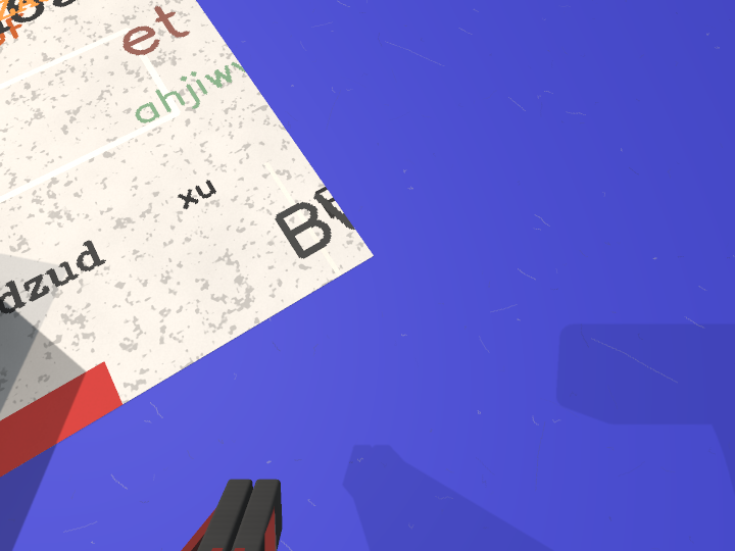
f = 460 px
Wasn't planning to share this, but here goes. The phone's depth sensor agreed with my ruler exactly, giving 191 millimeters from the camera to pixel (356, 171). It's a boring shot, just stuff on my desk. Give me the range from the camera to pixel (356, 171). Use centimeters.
19.1cm
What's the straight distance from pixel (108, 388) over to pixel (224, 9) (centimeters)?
18.1cm
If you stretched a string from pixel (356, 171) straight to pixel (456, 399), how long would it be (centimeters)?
9.8cm
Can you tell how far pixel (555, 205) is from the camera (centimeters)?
18.3cm
